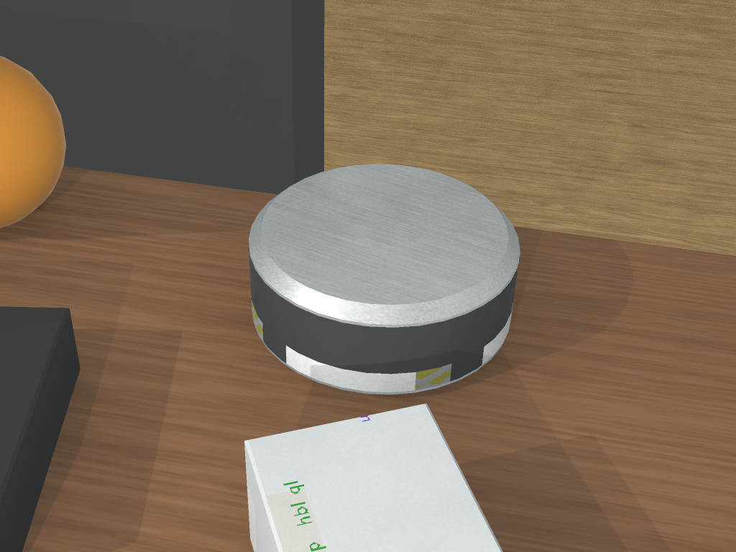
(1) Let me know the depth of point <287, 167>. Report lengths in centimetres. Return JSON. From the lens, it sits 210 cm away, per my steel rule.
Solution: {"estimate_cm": 210}
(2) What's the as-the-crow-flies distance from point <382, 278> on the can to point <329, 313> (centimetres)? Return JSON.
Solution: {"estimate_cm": 2.7}
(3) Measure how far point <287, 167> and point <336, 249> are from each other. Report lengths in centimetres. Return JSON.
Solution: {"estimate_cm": 168.7}
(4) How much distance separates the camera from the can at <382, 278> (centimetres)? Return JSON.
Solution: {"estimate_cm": 41.7}
